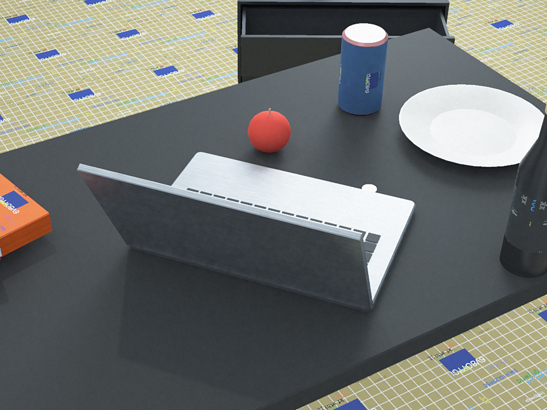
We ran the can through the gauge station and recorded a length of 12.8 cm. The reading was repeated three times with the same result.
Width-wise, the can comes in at 6.2 cm.
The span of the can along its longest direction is 12.8 cm.
